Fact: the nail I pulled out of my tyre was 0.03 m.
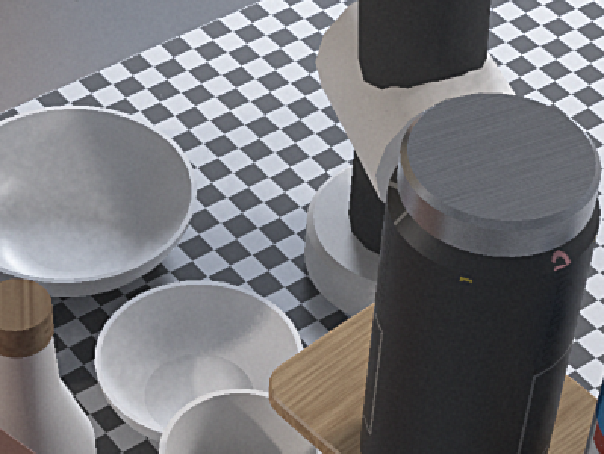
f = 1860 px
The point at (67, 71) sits 2.193 m from the camera.
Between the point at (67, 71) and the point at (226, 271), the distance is 1.121 m.
